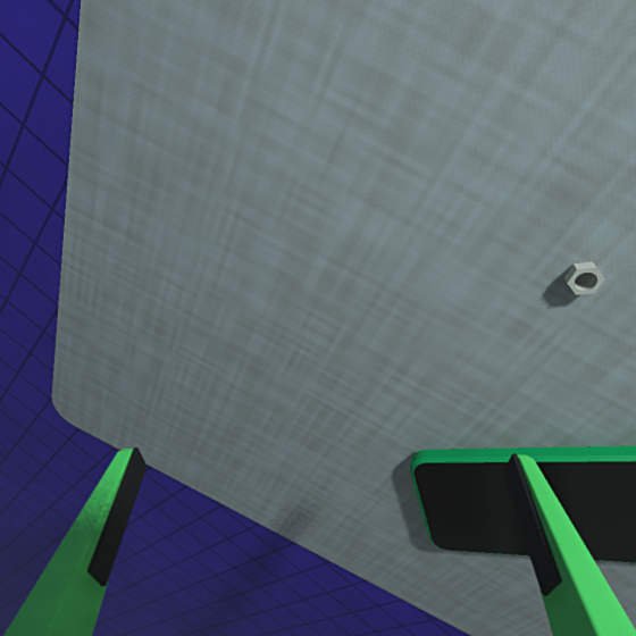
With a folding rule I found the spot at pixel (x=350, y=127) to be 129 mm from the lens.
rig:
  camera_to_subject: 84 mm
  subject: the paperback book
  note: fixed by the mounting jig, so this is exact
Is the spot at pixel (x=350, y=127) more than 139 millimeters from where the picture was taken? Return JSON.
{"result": false}
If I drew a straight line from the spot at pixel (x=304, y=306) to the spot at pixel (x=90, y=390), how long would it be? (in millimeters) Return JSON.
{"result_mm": 135}
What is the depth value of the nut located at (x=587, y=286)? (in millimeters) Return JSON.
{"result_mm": 132}
